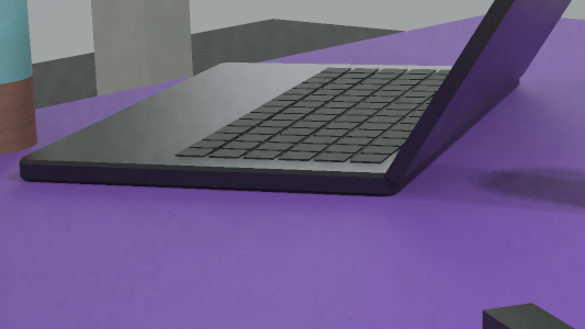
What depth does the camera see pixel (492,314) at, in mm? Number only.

618

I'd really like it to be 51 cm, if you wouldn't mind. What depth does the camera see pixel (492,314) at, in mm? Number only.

618

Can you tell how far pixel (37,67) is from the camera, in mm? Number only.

6153

